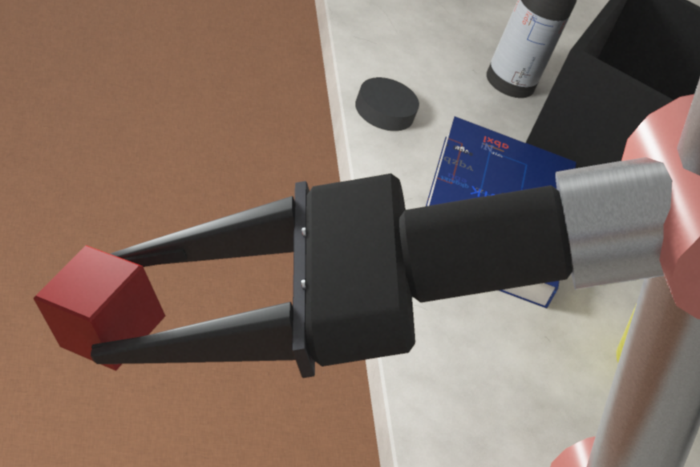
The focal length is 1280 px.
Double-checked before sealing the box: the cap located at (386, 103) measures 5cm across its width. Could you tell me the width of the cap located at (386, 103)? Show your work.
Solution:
Real size = 5.0 cm (from the question)
No estimate is needed, so the answer is 5.0 cm.
